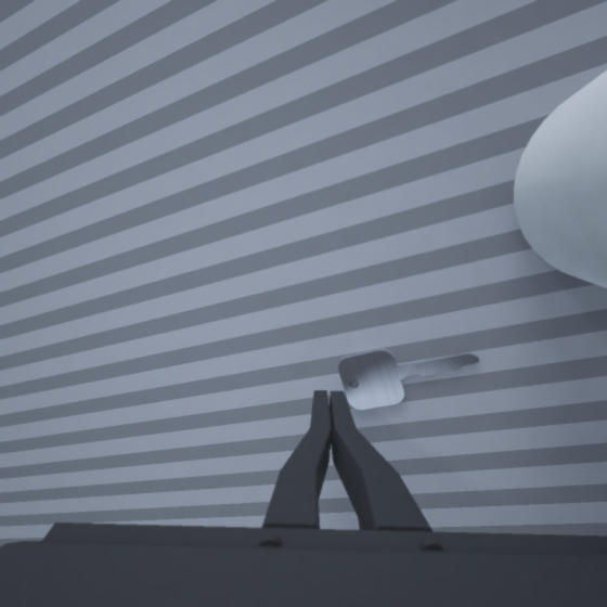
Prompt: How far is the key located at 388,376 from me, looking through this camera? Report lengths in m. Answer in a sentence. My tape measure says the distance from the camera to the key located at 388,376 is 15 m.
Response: About 0.15 m, going by the photo. Is 15 m a typo?

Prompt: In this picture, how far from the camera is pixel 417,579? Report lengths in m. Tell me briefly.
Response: 0.07 m or so.

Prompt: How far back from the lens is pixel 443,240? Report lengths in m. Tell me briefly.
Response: About 0.14 m.

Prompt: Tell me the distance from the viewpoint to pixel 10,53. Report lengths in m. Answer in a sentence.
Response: I'd estimate 0.17 m.

